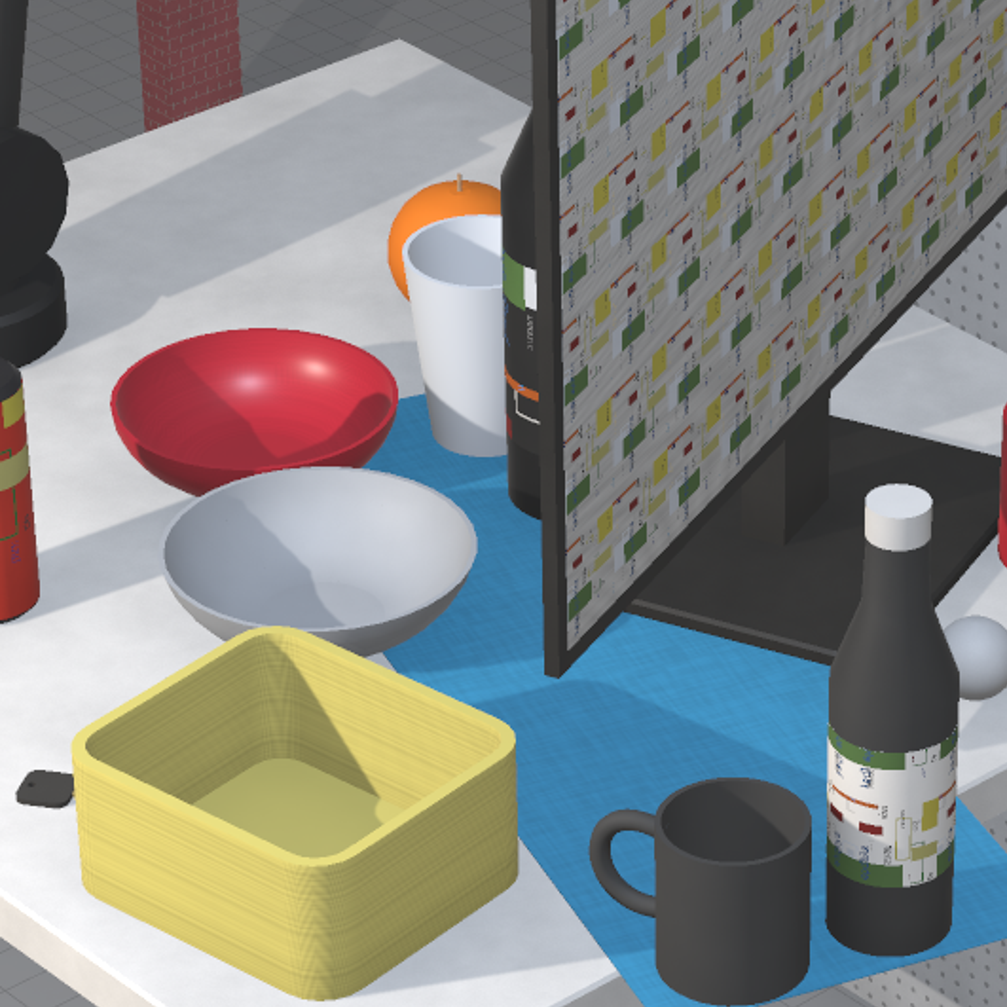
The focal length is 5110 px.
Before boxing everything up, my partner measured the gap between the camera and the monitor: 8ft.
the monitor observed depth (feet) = 8
